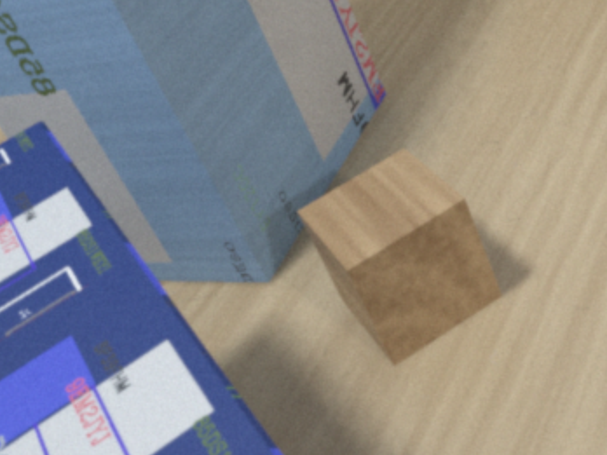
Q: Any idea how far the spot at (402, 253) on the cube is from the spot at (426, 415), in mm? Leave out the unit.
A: 35
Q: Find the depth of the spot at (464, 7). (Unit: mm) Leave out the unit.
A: 353
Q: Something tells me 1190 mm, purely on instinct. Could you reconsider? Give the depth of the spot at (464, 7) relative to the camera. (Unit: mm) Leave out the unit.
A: 353
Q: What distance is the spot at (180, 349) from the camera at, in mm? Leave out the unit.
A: 129
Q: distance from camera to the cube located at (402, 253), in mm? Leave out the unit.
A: 213
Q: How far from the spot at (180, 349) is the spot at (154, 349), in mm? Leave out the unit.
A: 4
